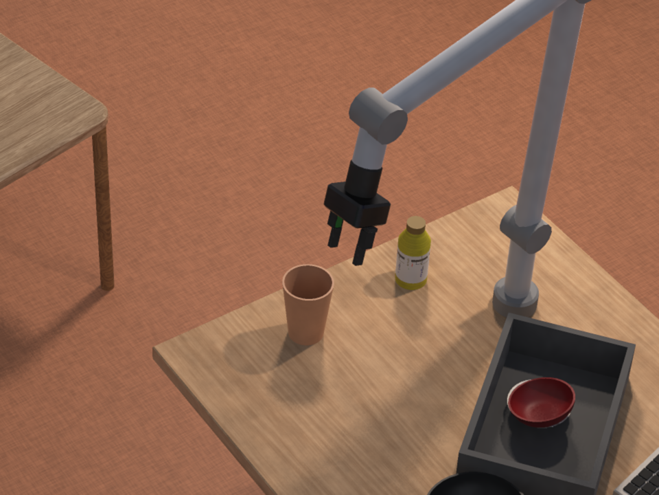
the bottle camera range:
10.1 feet.
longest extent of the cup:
0.4 feet.
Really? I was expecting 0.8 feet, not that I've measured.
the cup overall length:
0.4 feet.
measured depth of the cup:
9.7 feet.
